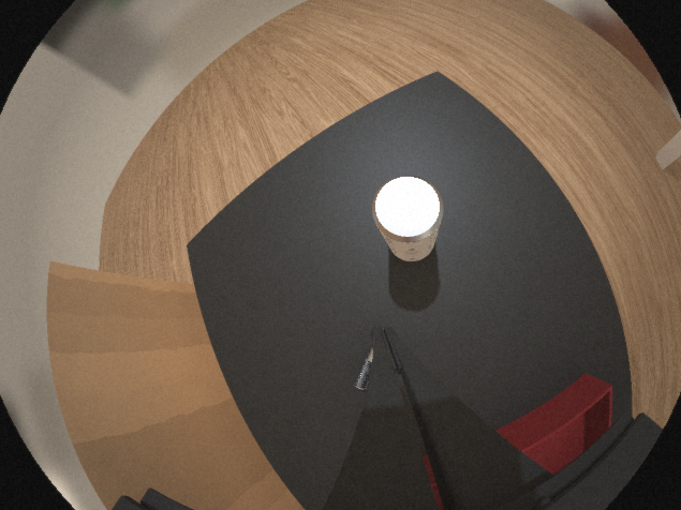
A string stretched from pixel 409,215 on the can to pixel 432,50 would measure 184.6 cm.
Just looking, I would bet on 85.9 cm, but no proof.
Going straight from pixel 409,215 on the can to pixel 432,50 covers 184.6 cm.
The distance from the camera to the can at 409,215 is 19.1 cm.
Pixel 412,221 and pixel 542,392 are 32.8 cm apart.
